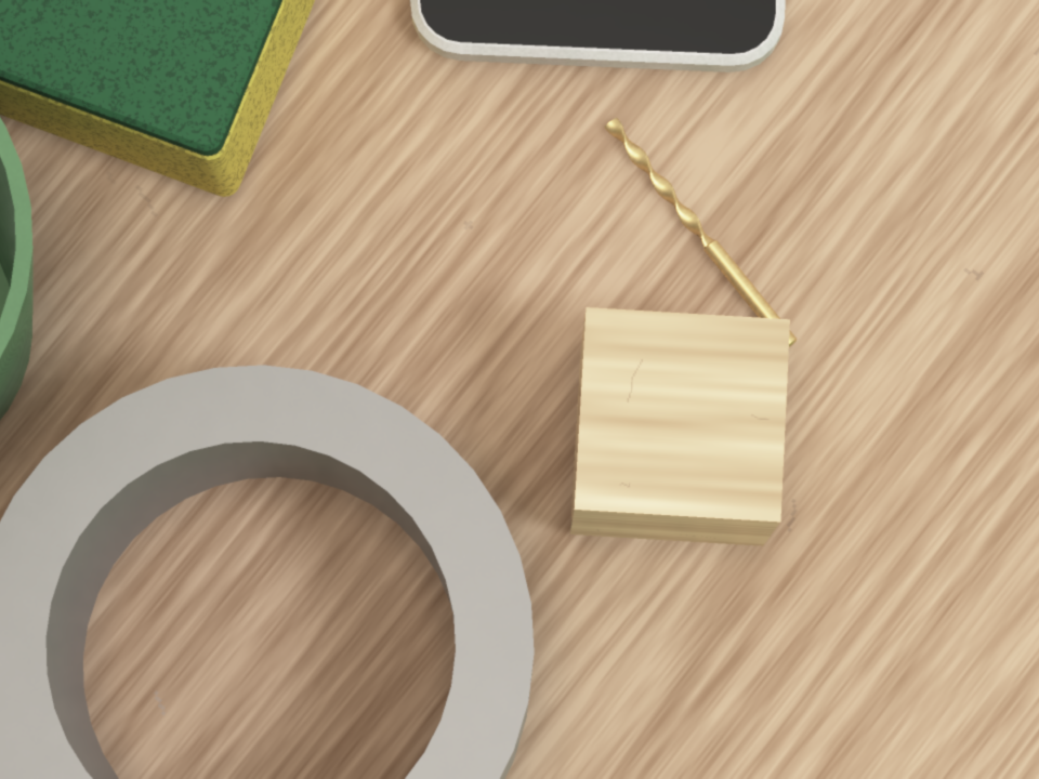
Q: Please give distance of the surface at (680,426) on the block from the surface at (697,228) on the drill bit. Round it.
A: 6 centimetres.
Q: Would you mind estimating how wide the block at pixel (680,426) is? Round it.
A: 4 centimetres.
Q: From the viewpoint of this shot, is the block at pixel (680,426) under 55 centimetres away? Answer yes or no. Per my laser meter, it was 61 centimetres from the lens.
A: No.
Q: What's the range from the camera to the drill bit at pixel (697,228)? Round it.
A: 66 centimetres.
